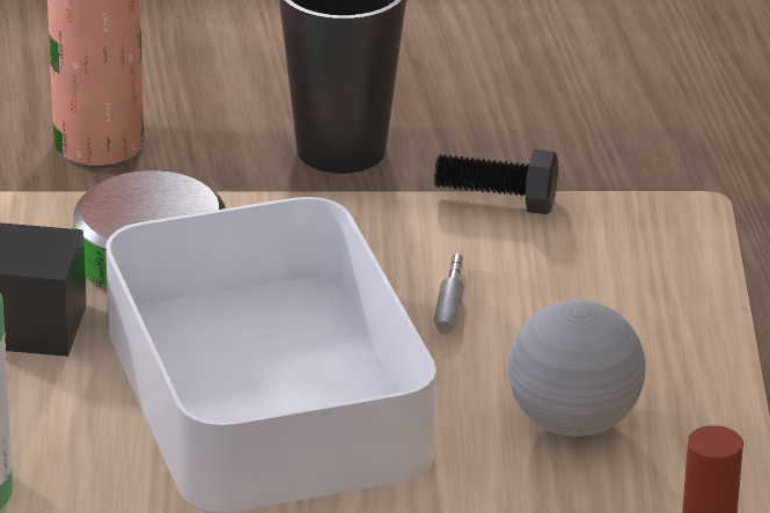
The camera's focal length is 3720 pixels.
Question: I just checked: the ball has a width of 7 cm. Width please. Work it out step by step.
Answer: Physical size: about 7.0 cm (from the question)
There's nothing to calculate: the width is 7.0 cm.
